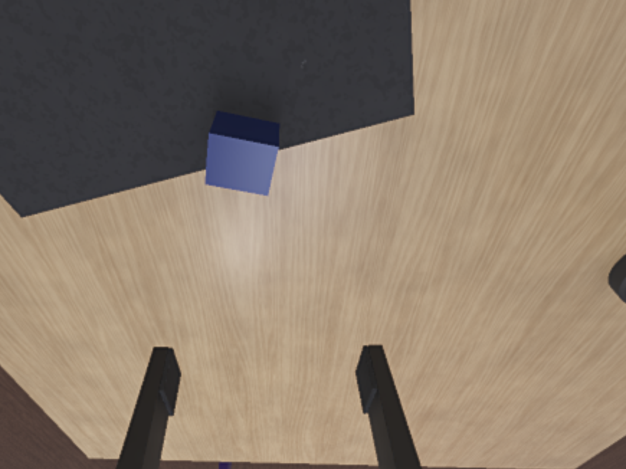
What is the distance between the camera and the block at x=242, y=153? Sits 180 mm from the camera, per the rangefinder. 180 mm
